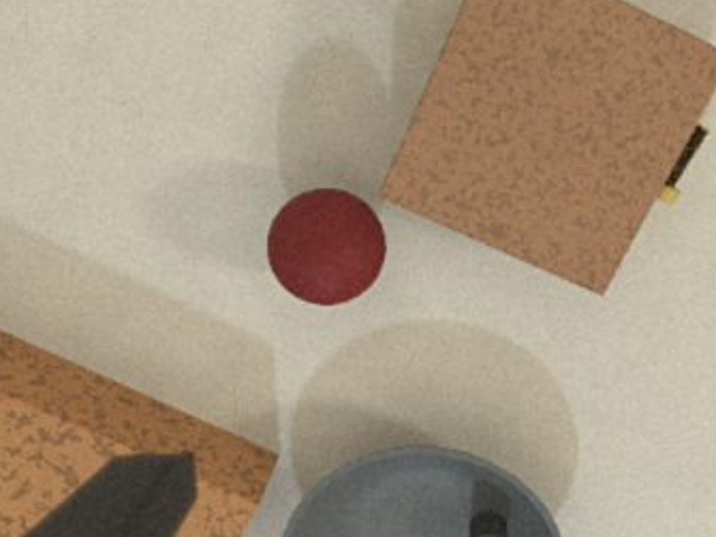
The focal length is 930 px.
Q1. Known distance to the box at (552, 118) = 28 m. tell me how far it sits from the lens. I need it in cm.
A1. That 28 m doesn't fit this picture. I'd estimate 28 cm.

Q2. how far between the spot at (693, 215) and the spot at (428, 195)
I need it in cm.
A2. ~10 cm

